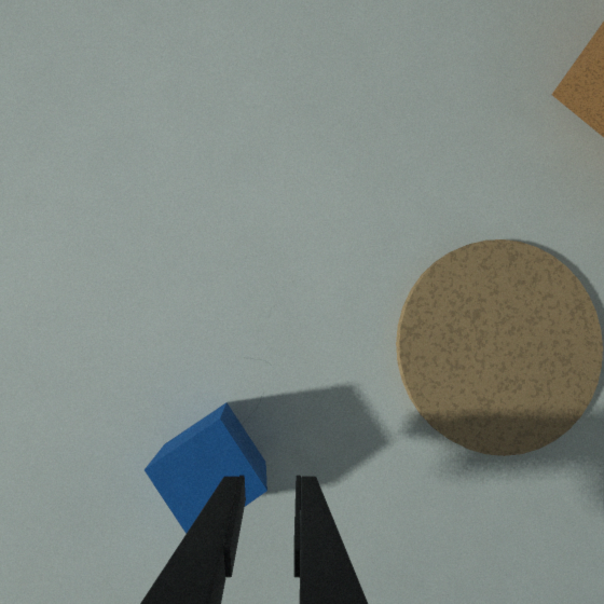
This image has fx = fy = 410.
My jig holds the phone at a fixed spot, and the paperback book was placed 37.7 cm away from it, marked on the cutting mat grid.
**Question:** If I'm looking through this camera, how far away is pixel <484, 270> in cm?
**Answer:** Around 16.5 cm

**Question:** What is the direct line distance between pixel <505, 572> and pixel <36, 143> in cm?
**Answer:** Around 24.8 cm

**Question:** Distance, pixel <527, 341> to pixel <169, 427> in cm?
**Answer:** Around 14.5 cm

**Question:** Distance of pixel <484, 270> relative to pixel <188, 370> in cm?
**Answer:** Around 12.4 cm

